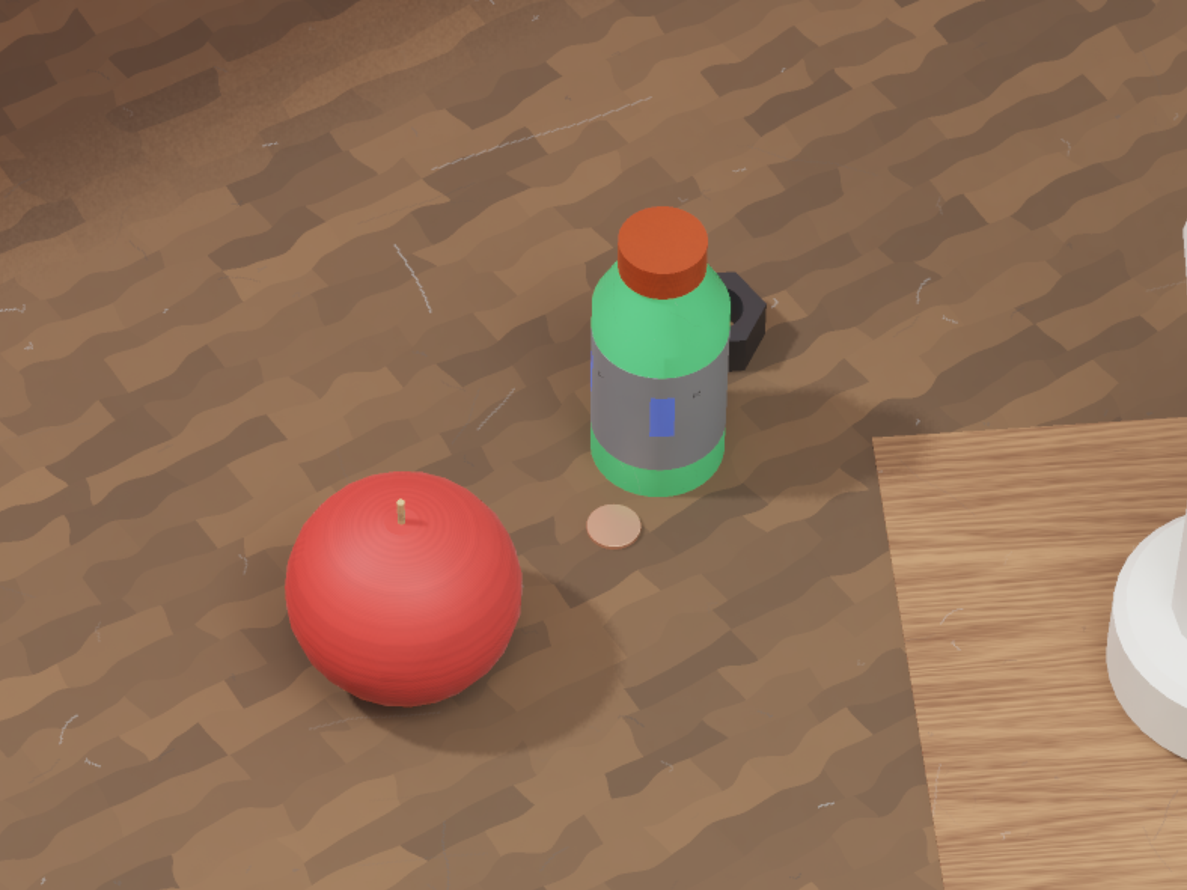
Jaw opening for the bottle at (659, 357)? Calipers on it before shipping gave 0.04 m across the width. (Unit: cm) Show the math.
True span ≈ 4.0 cm (as stated)
There's nothing to calculate: the width is 4.0 cm.
